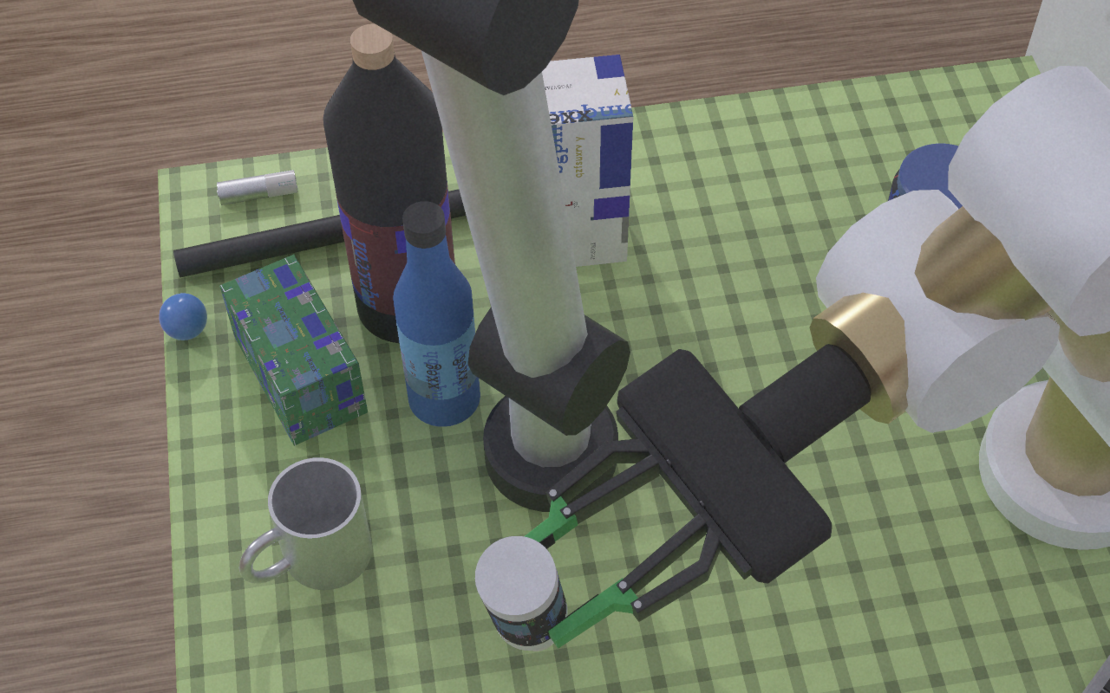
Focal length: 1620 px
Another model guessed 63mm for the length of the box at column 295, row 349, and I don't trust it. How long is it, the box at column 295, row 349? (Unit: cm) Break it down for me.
Distance ~ 132.0 cm
Edges: (253, 271), (337, 425)
Apparent size = sqrt((337 - 253)**2 + (425 - 271)**2) = 175 px
True size = distance * apparent size / focal length = 132.0 * 175 / 1620 = 14.3 cm
